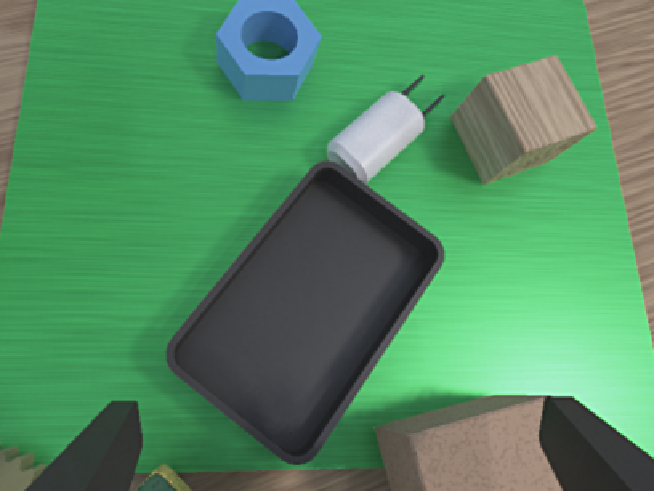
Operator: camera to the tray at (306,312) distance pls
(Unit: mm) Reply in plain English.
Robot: 213 millimetres.
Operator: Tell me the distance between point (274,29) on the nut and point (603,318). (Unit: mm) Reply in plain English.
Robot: It's about 192 millimetres.
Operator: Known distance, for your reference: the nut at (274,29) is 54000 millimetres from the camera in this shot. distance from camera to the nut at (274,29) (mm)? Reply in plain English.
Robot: About 237 millimetres, going by the photo. Is 54000 millimetres a typo?
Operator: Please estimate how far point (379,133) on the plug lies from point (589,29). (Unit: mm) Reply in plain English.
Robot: roughly 144 millimetres
